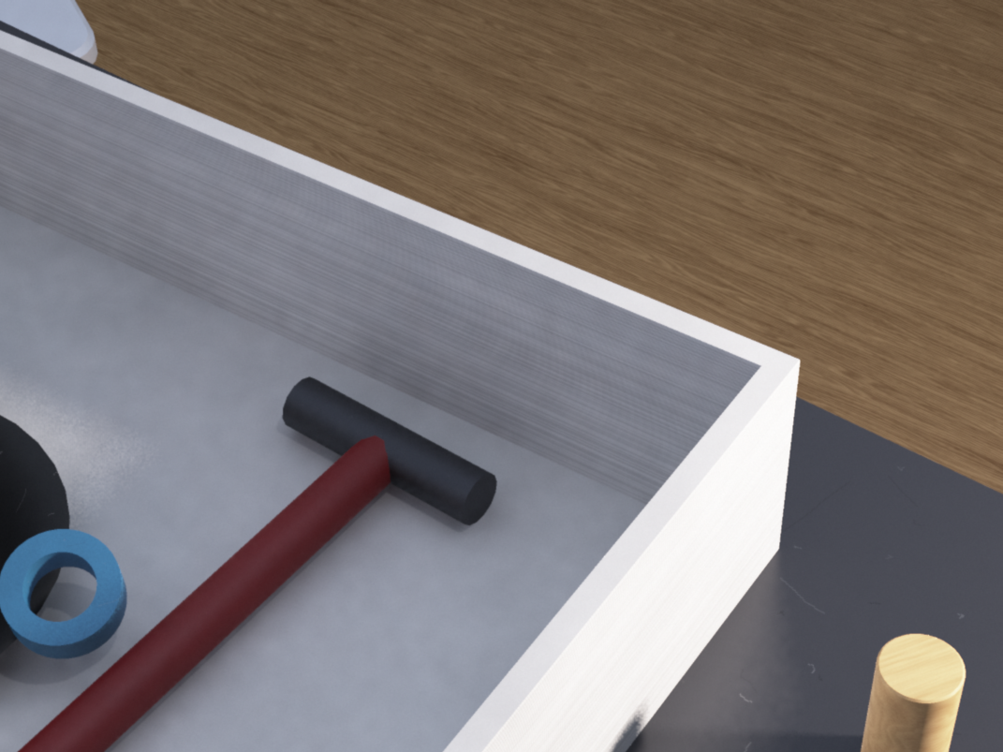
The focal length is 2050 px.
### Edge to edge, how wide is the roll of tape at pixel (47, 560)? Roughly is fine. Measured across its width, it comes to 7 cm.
7 cm

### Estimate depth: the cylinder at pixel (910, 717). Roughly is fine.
107 cm

